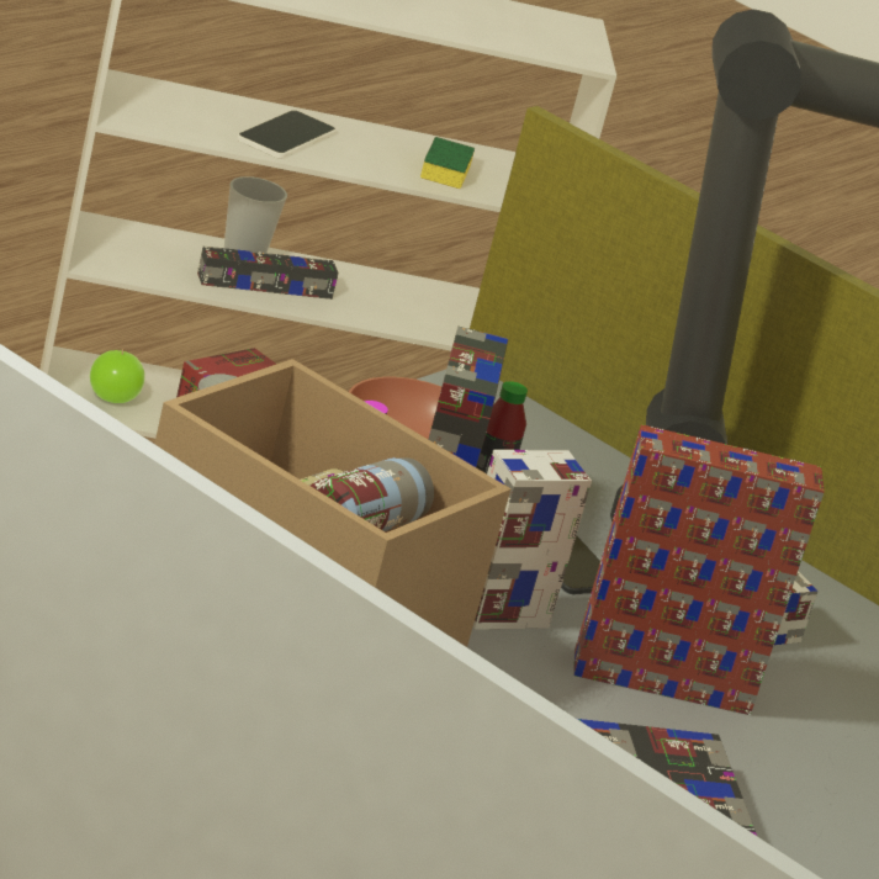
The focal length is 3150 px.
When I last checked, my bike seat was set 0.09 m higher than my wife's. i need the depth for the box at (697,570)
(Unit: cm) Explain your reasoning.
Actual size ≈ 20.1 cm
Edge pixels: (605, 544), (788, 598)
Apparent size = √((788 - 605)² + (598 - 544)²) = 191 px
Distance from the camera = focal length · actual size / apparent size = 3150 · 20.1 / 191 = 331.5 cm
